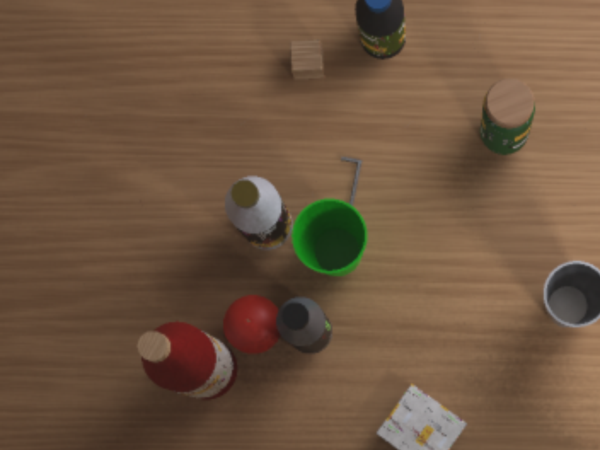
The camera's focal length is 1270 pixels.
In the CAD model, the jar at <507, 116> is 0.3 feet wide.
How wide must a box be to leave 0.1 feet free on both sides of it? 0.5 feet
